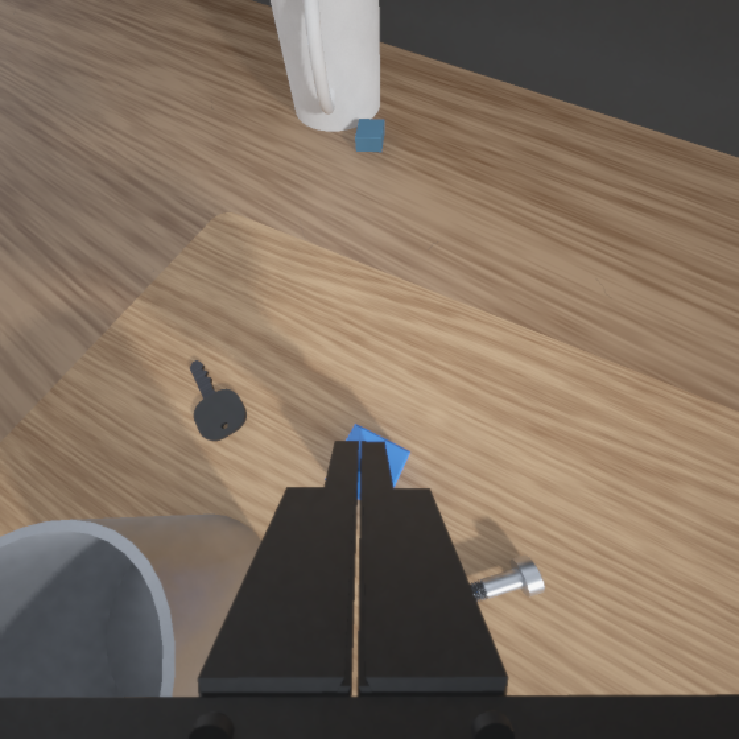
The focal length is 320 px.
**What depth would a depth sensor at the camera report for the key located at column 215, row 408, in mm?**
190

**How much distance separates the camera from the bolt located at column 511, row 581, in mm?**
143

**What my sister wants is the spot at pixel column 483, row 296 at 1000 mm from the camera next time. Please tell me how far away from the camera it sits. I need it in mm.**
217

